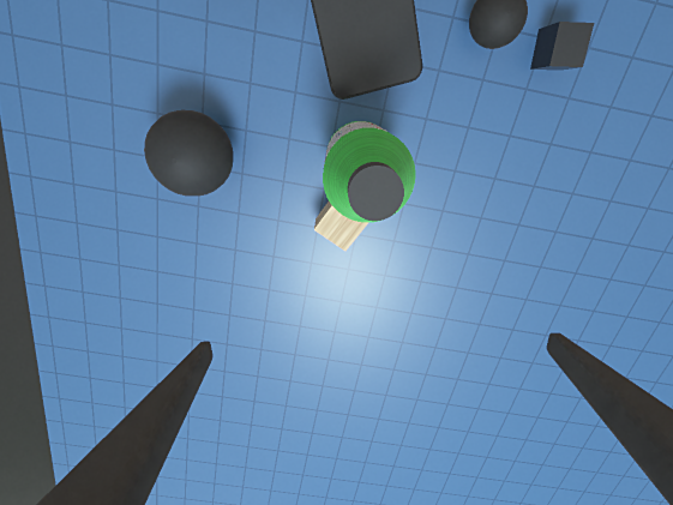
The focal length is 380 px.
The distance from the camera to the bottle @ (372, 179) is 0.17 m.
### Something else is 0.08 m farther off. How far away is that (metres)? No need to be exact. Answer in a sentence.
Going by the figure you gave, it's 0.25 m.

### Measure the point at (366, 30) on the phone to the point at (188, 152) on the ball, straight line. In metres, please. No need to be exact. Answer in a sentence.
Going straight from the point at (366, 30) on the phone to the point at (188, 152) on the ball covers 0.14 m.

